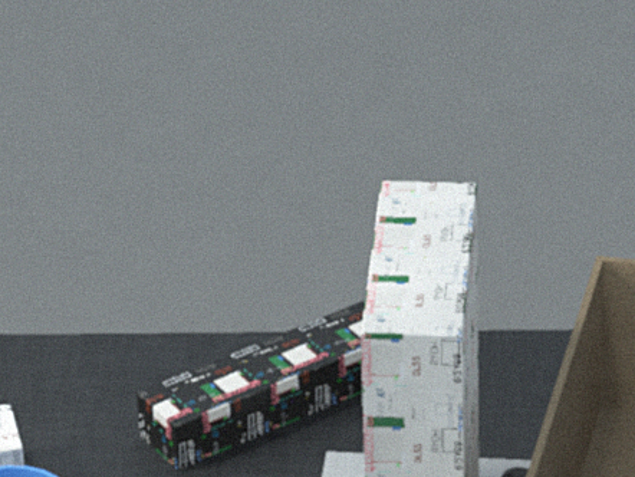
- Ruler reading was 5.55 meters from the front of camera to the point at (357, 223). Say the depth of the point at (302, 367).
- 3.24 meters
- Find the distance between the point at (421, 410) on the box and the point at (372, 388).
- 0.04 meters
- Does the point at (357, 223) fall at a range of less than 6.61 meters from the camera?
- Yes
